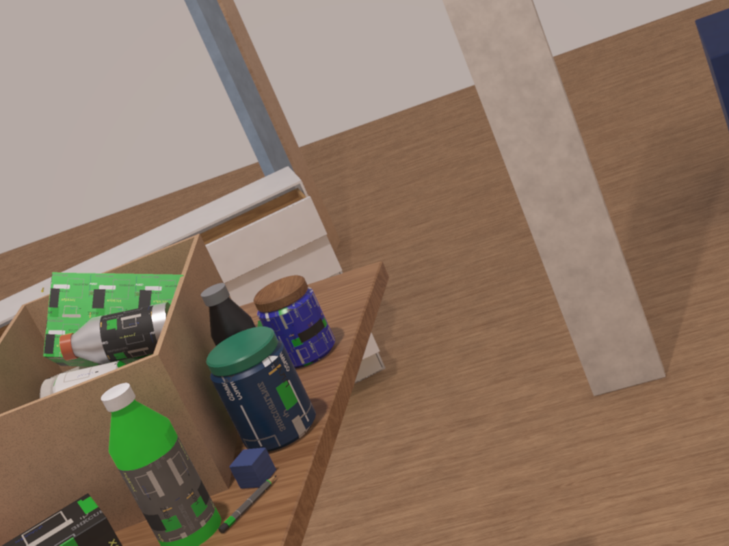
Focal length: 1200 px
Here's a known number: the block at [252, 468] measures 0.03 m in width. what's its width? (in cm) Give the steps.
True span = 3.0 cm, as given
No estimate is needed, so the answer is 3.0 cm.
